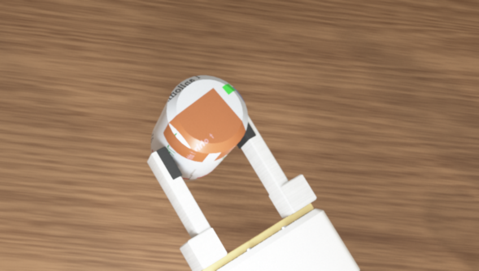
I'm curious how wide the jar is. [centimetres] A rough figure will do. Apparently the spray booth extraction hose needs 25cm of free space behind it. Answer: About 6cm across.
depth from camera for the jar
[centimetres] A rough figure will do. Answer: The camera is 44cm from the jar.
